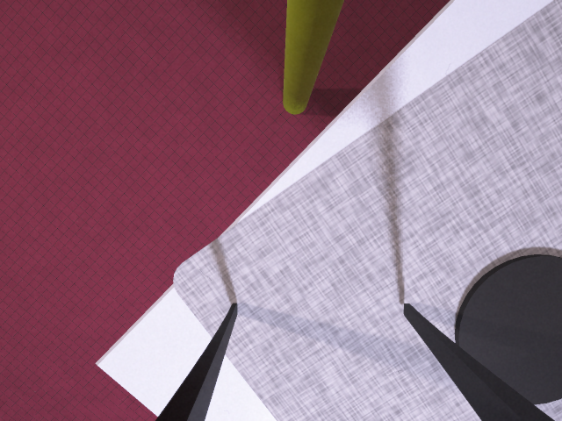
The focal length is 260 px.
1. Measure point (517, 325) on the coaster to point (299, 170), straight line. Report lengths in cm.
about 17 cm
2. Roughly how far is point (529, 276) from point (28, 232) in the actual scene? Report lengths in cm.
about 140.5 cm
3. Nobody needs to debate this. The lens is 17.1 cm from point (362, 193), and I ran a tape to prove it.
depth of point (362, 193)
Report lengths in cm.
17.1 cm
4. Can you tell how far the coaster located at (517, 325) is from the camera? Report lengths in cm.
about 17.7 cm
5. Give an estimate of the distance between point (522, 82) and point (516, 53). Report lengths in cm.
about 1.8 cm
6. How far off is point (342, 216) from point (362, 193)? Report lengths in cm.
about 1.9 cm
